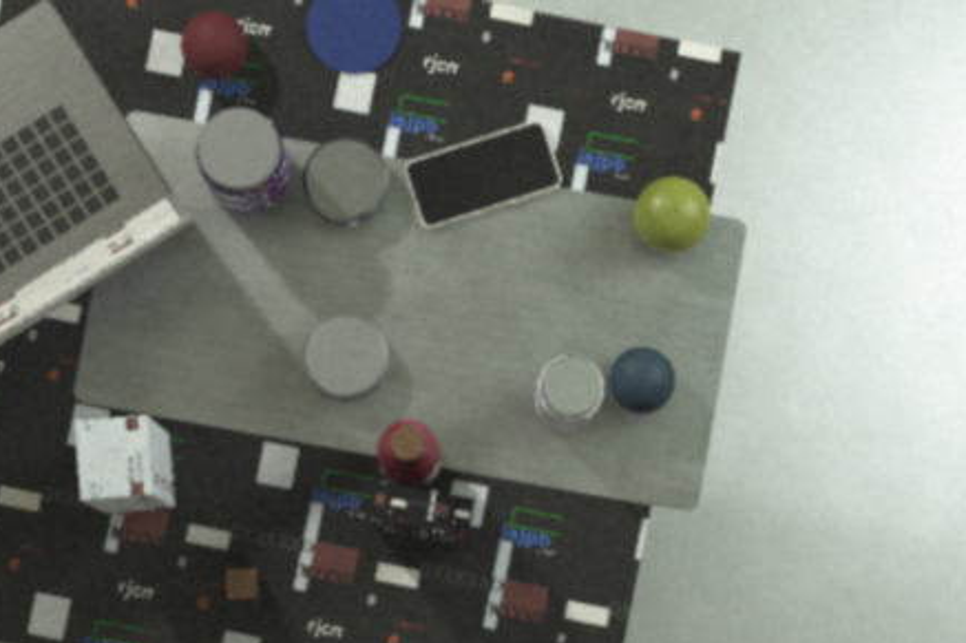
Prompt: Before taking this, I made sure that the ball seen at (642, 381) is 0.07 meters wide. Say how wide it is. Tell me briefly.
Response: According to the information above, 0.07 meters.

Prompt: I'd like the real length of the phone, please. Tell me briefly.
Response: 0.16 meters end to end.

